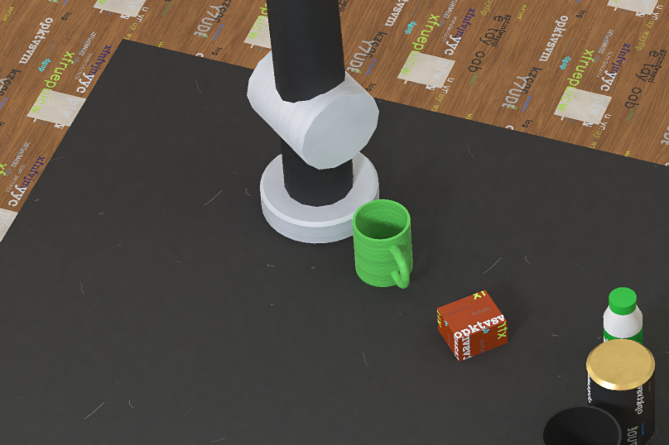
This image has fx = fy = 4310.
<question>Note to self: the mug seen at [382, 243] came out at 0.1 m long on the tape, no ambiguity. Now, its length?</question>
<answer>0.1 m</answer>
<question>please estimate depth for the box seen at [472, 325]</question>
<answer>about 4.86 m</answer>
